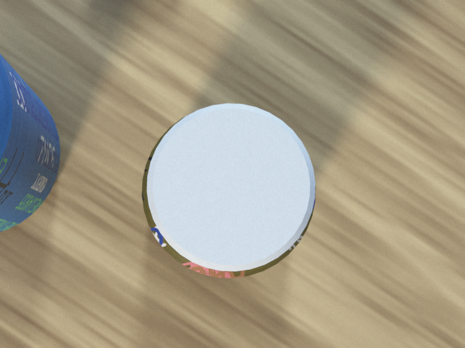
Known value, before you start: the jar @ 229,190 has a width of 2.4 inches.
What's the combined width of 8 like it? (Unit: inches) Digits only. 19.2
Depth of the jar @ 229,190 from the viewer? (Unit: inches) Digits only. 13
